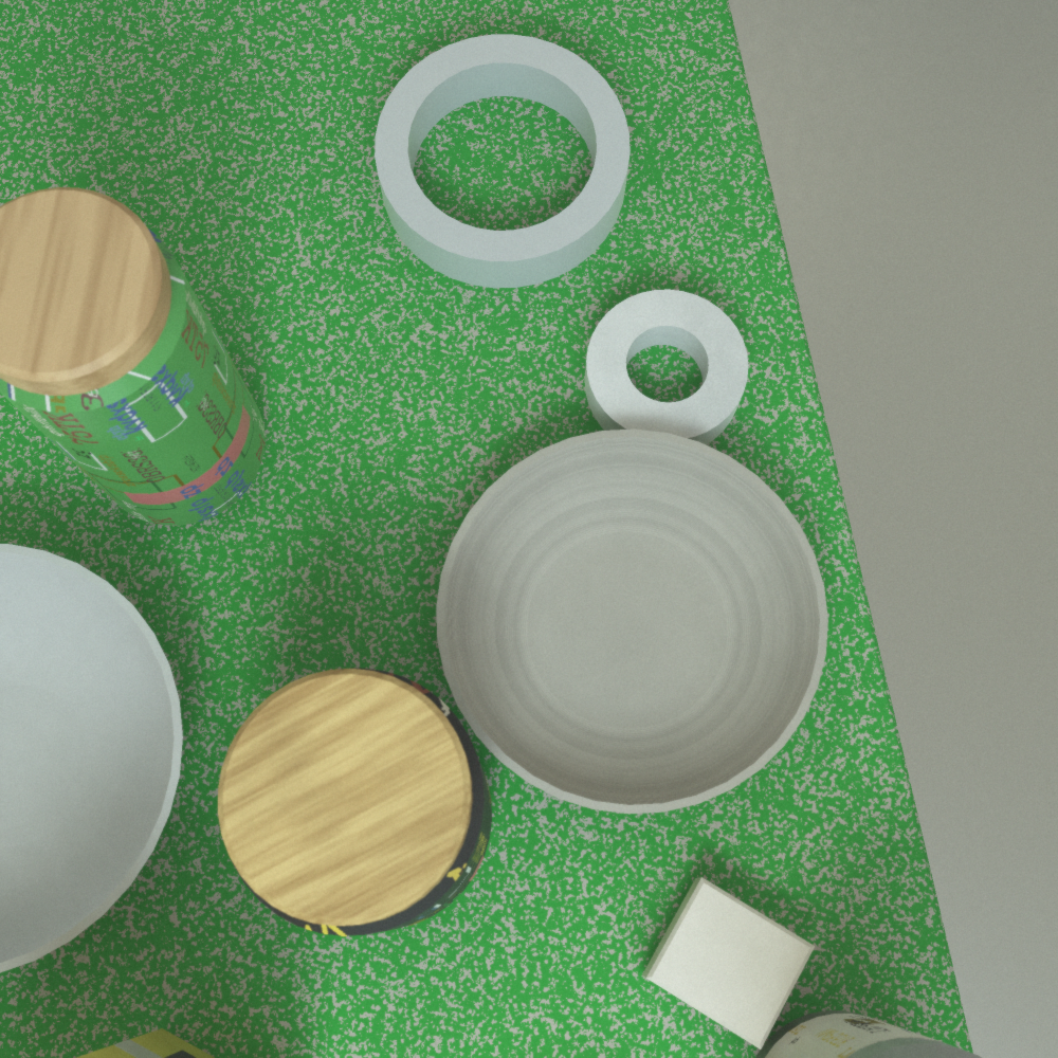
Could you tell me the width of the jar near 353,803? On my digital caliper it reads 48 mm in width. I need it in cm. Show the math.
Real size = 4.8 cm (as stated)
There's nothing to calculate: the width is 4.8 cm.
